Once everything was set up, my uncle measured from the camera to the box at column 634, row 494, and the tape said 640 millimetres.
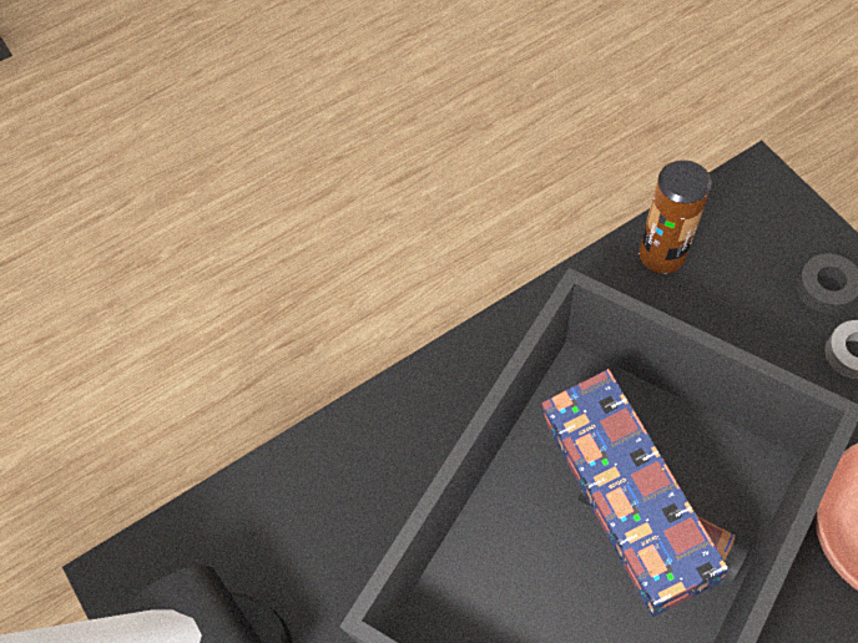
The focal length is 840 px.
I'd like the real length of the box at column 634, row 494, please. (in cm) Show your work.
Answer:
Depth ≈ 64.0 cm (from the question)
Edge pixels: (576, 385), (692, 596)
Span in the image = sqrt((692 - 576)^2 + (596 - 385)^2) = 241 px
Physical span = depth * span in the image / focal length = 64.0 * 241 / 840 = 18.4 cm
